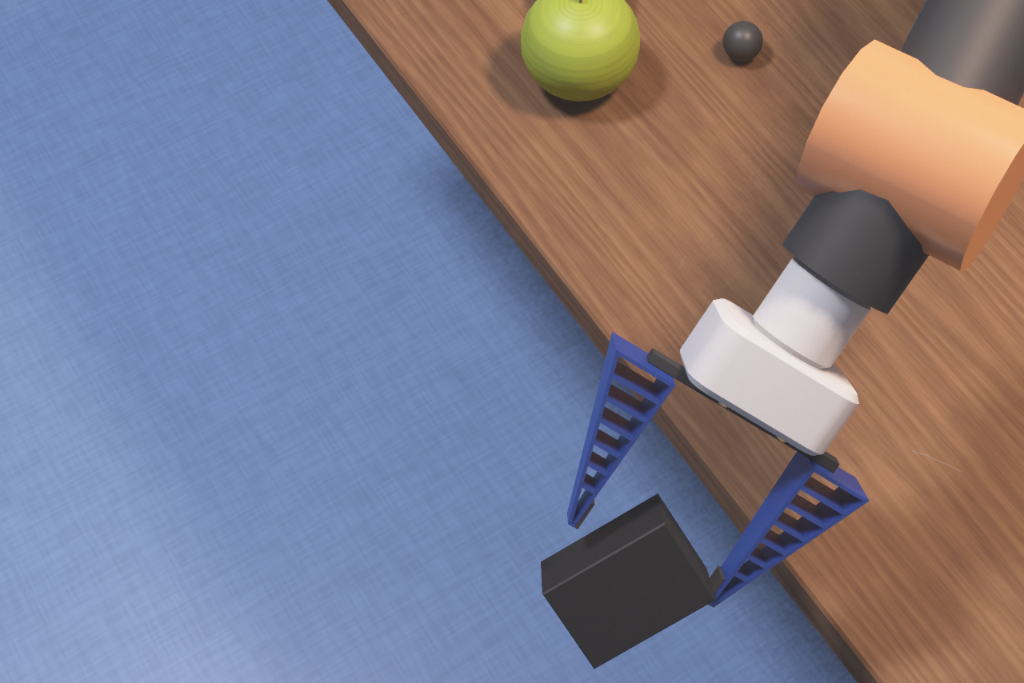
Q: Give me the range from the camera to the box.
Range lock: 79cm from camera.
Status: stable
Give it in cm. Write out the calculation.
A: Depth ≈ 79.0 cm (given)
There's nothing to calculate: the depth is 79.0 cm.
